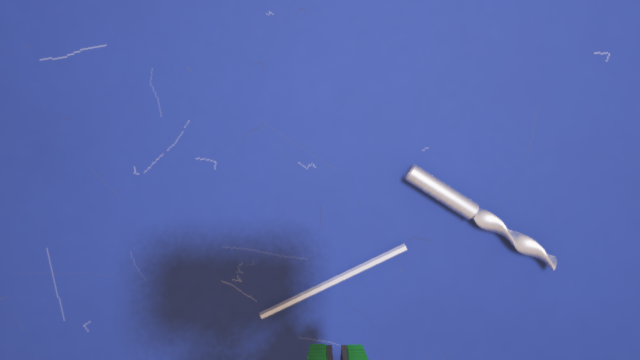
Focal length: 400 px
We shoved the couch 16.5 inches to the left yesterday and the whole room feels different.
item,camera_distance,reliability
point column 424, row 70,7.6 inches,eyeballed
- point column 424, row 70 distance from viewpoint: 7.7 inches
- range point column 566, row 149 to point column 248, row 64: 6.4 inches
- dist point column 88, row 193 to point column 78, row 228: 0.8 inches
